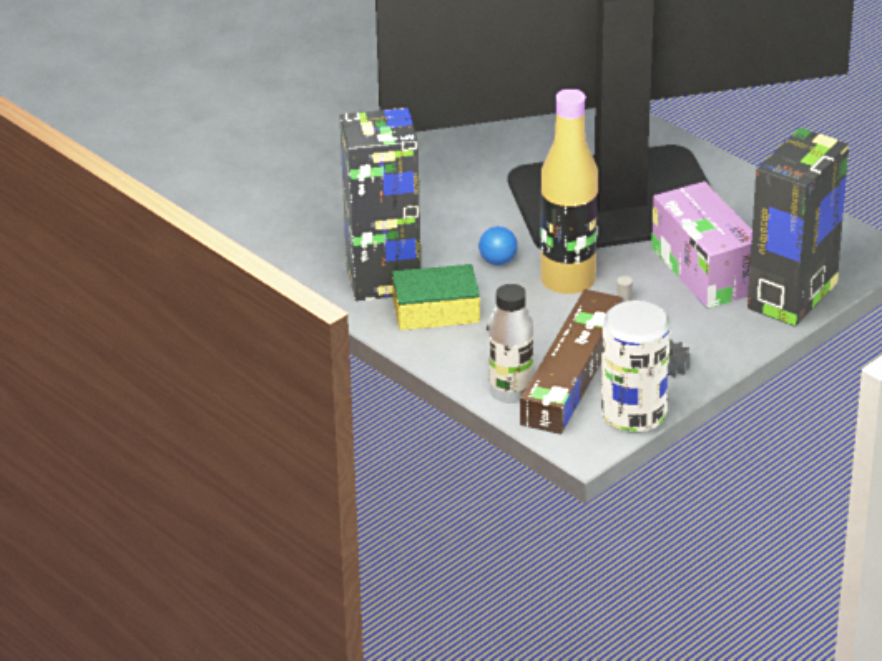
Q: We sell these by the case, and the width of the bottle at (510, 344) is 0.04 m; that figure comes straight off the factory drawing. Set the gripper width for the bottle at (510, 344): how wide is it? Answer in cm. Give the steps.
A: True size = 4.0 cm (from the question)
So the width is 4.0 cm.
